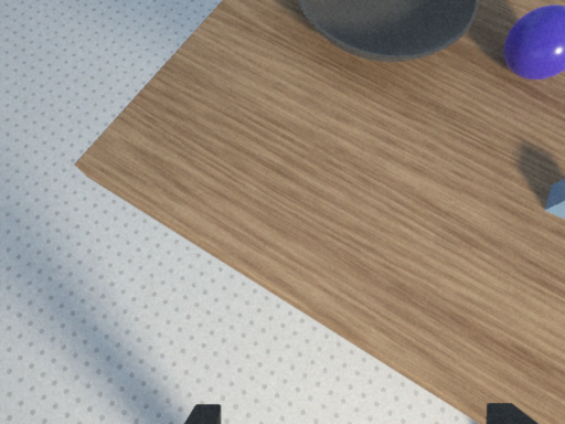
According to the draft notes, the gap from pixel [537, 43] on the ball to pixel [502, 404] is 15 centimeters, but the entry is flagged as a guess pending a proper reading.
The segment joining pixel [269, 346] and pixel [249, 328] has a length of 7.5 centimeters.
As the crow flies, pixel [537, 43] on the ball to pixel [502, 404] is 31.6 centimeters.
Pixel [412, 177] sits 31.1 centimeters from the camera.
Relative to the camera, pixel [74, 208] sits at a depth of 117.2 centimeters.
